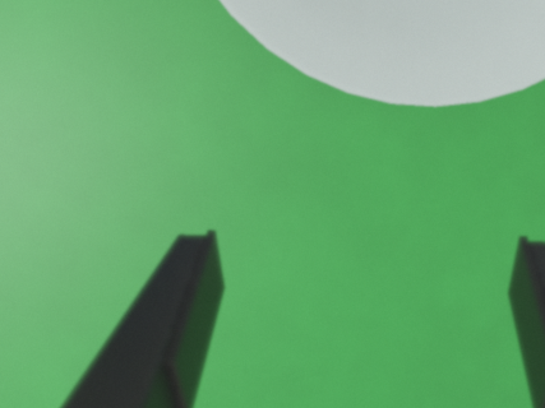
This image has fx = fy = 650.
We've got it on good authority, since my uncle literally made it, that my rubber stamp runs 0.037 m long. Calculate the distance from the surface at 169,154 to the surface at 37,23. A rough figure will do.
Close to 0.08 m.
